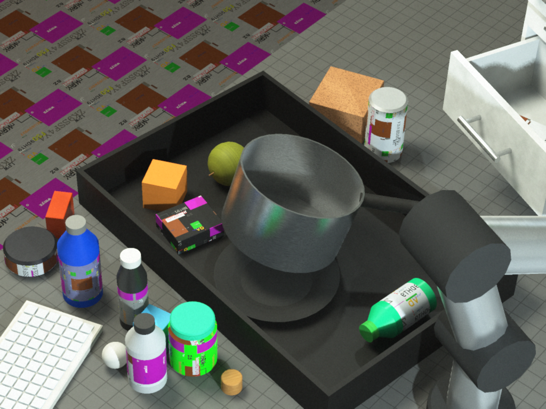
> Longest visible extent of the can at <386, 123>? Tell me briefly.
Probably 0.12 m.
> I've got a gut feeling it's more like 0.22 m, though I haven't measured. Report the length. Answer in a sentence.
I'd say 0.12 m.
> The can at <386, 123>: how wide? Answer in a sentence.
That'd be about 0.07 m.
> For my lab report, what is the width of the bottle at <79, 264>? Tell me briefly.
0.06 m or so.
